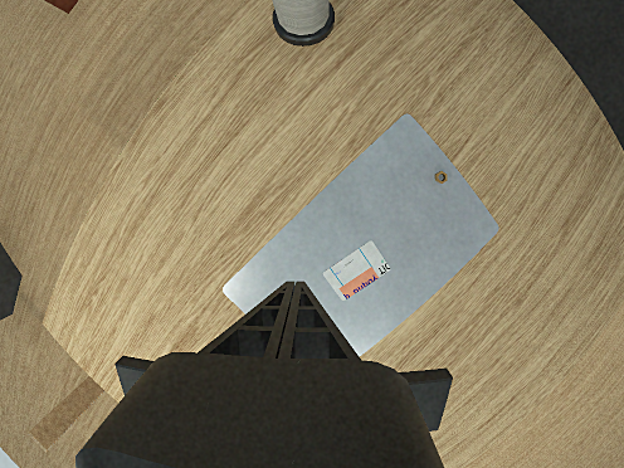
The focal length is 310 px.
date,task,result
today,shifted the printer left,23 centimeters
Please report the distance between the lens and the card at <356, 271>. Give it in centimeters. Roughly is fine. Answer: 45 centimeters
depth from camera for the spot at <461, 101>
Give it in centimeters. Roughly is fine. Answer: 40 centimeters
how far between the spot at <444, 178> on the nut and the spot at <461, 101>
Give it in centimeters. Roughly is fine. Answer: 12 centimeters
